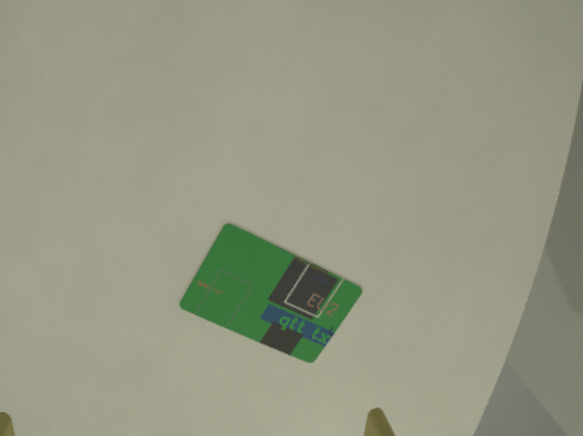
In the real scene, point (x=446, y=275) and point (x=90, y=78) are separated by 217mm, point to point.
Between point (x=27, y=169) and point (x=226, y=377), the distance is 159mm.
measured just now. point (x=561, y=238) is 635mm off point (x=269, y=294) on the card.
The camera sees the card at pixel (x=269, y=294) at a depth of 288mm.
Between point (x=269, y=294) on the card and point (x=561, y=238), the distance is 635mm.
